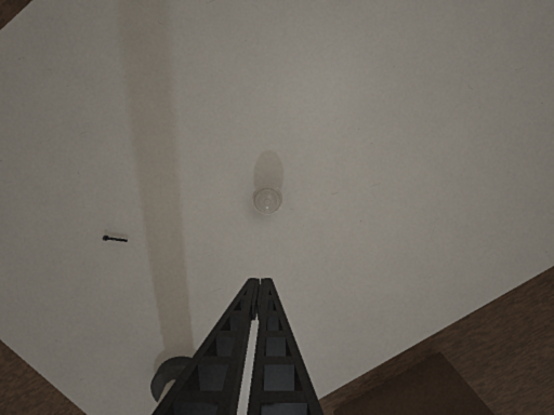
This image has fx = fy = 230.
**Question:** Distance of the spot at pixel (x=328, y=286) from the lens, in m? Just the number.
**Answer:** 0.352

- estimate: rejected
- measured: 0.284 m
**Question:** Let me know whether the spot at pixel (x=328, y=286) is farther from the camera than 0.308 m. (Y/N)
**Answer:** N

